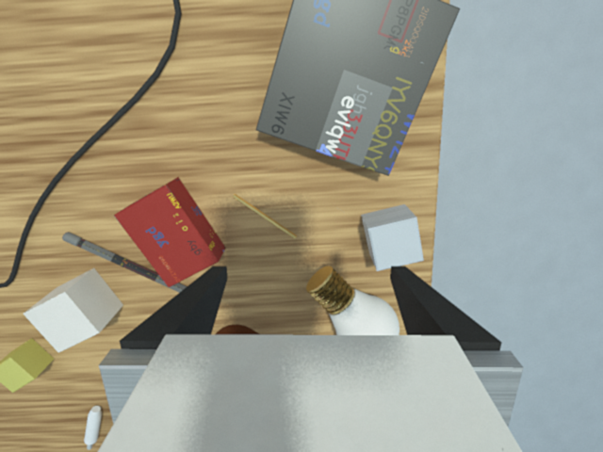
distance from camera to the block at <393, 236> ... 241 millimetres
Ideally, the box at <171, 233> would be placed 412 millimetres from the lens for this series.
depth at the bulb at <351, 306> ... 256 millimetres
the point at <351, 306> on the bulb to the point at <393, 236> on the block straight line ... 57 millimetres
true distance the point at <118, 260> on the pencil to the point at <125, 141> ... 90 millimetres
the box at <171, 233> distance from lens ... 247 millimetres
